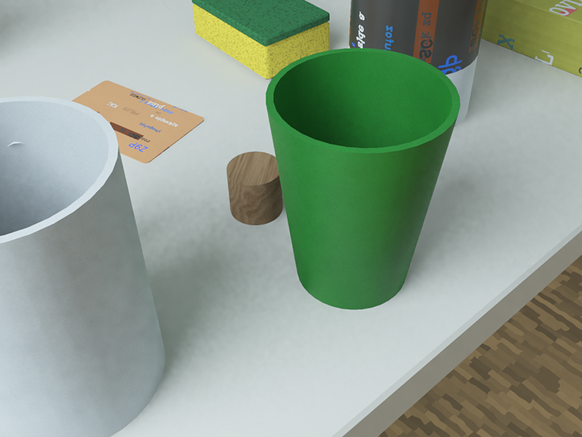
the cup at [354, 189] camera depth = 25.2 cm
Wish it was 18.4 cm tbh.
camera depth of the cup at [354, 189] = 25.2 cm
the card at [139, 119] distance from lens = 42.5 cm
